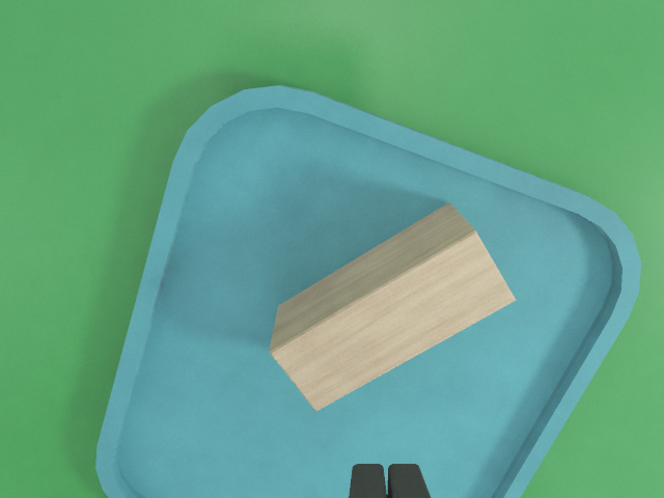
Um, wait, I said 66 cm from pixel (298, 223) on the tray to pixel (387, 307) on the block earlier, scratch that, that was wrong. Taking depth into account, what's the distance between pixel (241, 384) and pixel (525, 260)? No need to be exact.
12 cm
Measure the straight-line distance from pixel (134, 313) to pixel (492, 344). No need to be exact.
14 cm
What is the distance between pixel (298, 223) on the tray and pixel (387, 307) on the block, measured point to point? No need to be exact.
5 cm
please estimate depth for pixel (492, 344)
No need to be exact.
21 cm
